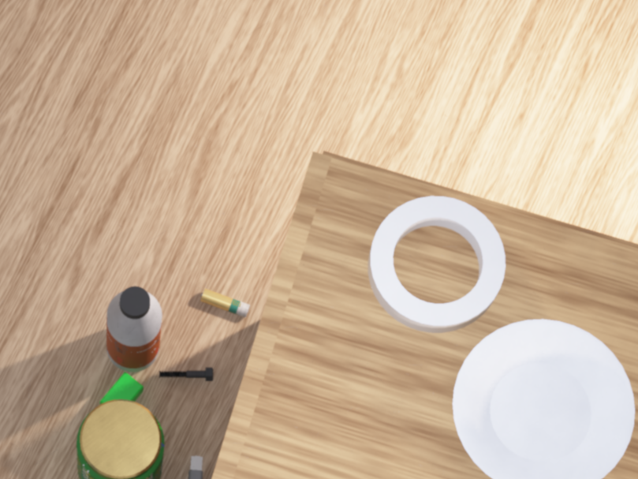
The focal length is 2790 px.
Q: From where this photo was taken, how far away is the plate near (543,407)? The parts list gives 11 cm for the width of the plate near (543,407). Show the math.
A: True size = 11.0 cm (from the question)
Opposite edges: (479, 343), (608, 472)
Size in pixels = sqrt((608 - 479)**2 + (472 - 343)**2) = 182 px
Depth = focal length * true size / size in pixels = 2790 * 11.0 / 182 = 168.6 cm
